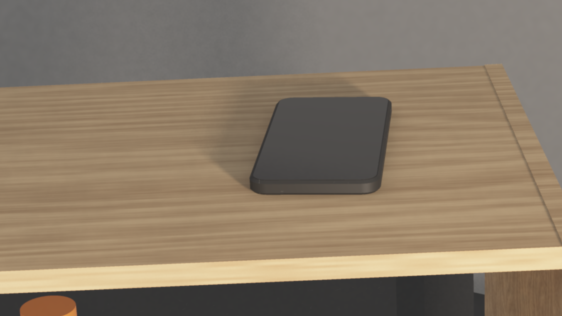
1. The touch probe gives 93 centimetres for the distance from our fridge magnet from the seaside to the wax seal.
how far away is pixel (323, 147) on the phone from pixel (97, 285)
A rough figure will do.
My estimate is 17 centimetres.
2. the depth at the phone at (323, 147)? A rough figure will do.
86 centimetres from the camera.
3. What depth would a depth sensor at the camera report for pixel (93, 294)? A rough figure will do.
Close to 389 centimetres.
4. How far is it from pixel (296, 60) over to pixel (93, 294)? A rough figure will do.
Looks like 76 centimetres.
